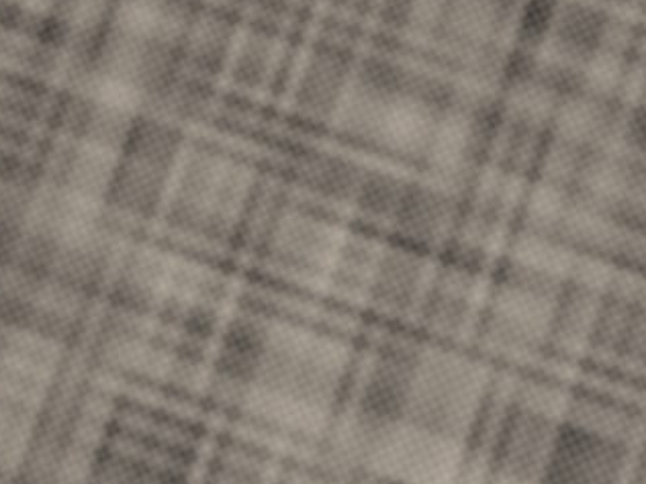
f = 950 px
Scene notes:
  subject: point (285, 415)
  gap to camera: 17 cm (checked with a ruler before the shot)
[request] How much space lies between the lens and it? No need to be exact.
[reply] 17 cm
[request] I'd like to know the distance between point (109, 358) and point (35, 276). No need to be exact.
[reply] about 2 cm
